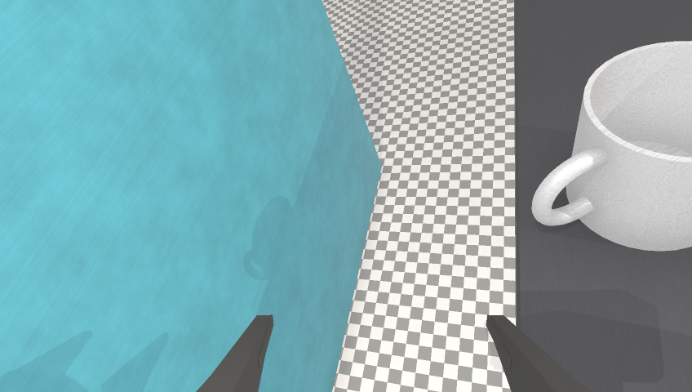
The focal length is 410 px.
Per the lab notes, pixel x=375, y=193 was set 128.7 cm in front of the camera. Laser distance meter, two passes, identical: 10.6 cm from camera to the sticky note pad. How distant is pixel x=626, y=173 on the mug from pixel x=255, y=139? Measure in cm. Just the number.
54.6

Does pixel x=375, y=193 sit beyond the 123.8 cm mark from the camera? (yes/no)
Yes.

